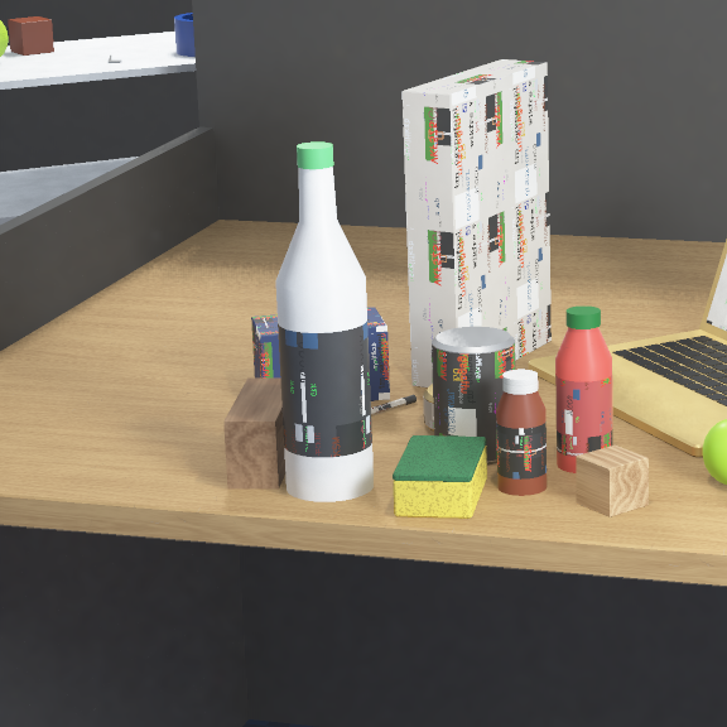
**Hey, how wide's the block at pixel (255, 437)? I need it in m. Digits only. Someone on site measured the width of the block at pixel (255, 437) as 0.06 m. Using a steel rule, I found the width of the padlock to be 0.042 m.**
0.06

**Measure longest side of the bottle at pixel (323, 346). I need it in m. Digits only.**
0.37

